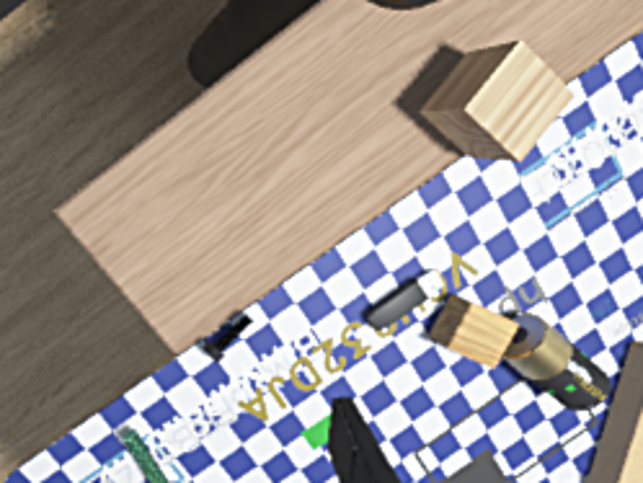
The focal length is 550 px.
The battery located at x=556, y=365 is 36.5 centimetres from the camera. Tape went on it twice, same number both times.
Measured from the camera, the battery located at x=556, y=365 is 36.5 centimetres away.
